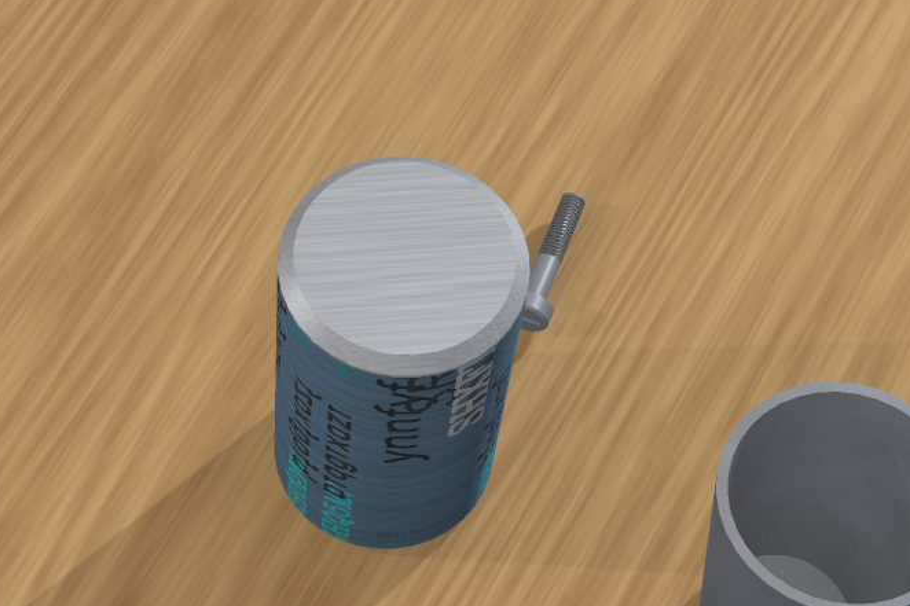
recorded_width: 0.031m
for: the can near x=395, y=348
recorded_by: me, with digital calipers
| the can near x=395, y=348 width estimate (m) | 0.031 |
